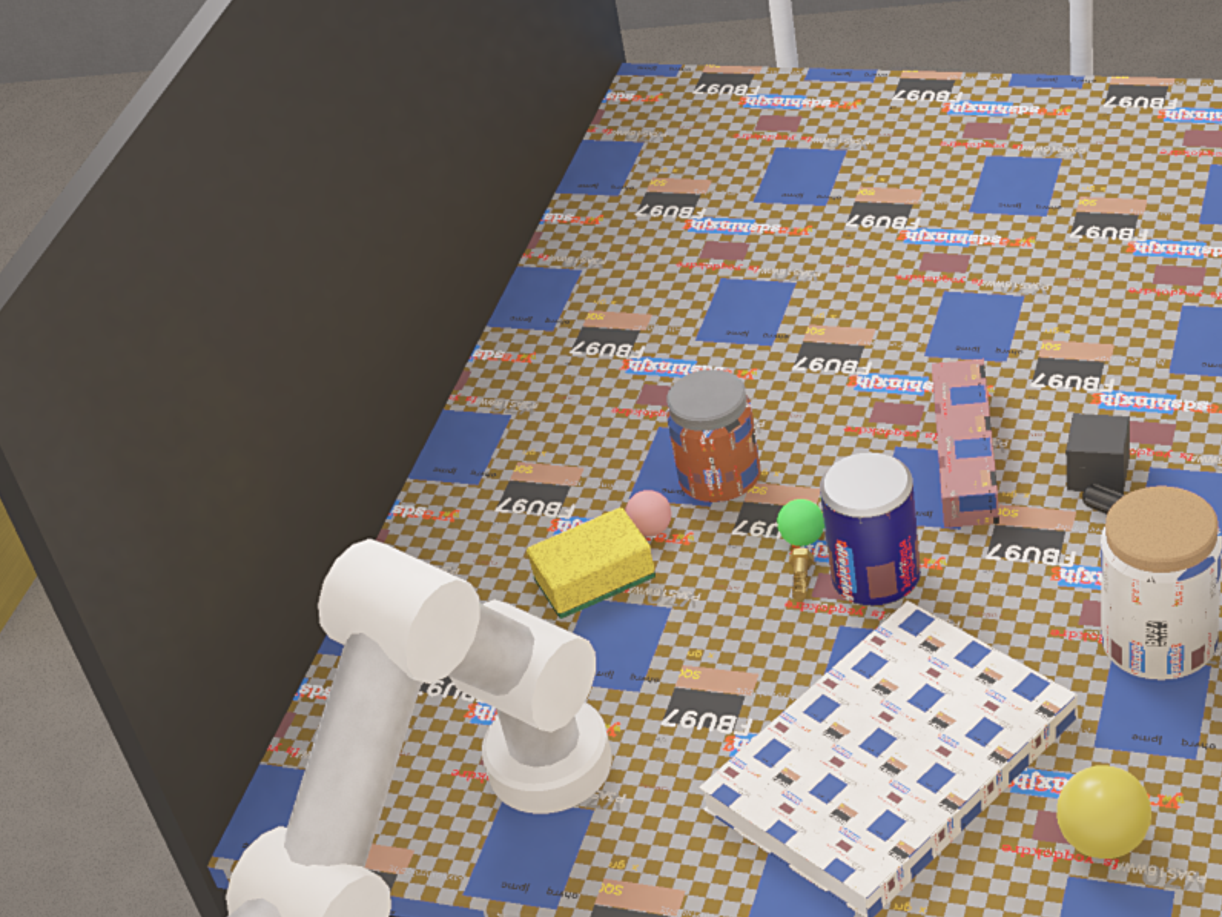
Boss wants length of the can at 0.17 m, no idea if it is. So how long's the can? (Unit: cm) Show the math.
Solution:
Depth ≈ 180.7 cm
Edges: (863, 453), (877, 606)
Size in pixels = sqrt((877 - 863)^2 + (606 - 453)^2) = 154 px
Focal length ≈ 2240 px
True size = depth * size in pixels / focal length = 180.7 * 154 / 2240 = 12.4 cm
